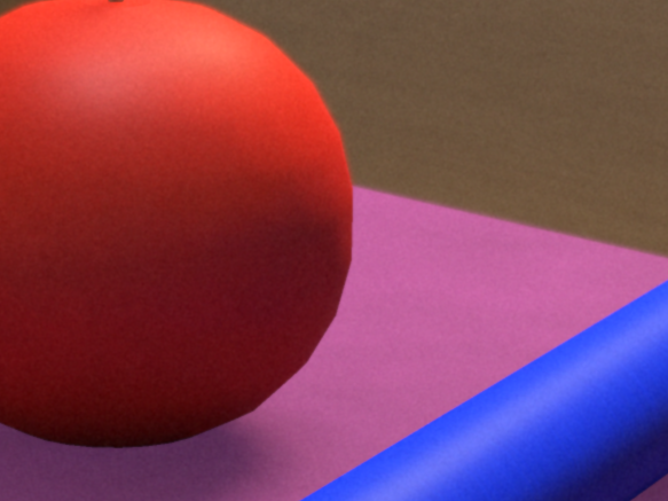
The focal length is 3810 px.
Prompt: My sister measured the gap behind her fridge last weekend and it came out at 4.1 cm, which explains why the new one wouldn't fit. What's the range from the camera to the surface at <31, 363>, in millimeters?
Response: 565 mm

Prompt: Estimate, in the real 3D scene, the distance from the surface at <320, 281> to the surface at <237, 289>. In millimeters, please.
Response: 18 mm

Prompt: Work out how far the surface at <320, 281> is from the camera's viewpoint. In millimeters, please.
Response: 577 mm

